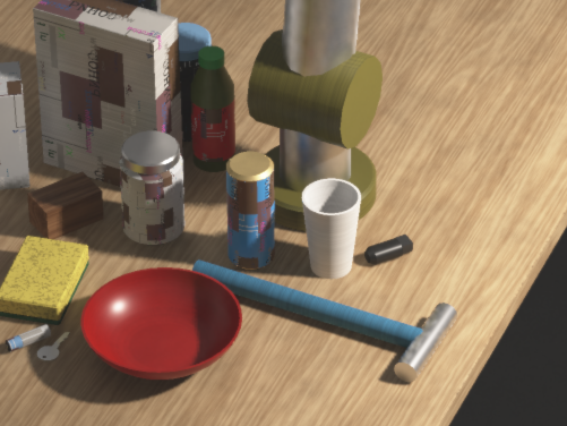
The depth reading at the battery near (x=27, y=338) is 3.21m.
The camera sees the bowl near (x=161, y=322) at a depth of 3.25m.
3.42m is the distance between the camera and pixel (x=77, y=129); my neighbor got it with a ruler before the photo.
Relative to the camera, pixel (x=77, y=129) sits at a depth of 3.42m.
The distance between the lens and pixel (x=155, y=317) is 3.25m.
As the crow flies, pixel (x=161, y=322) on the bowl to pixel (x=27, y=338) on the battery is 0.15m.
